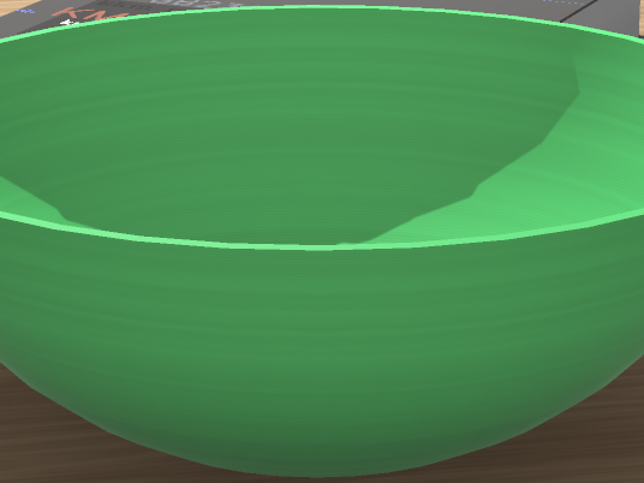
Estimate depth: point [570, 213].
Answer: Around 61.9 cm.
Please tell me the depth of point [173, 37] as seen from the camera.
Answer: Around 64.5 cm.
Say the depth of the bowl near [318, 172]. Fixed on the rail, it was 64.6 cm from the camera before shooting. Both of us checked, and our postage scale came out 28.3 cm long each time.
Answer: 64.6 cm.
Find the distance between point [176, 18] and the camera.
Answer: Around 64.5 cm.
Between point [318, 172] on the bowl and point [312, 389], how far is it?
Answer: Around 15.9 cm.
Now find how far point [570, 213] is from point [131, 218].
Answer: Around 10.2 cm.
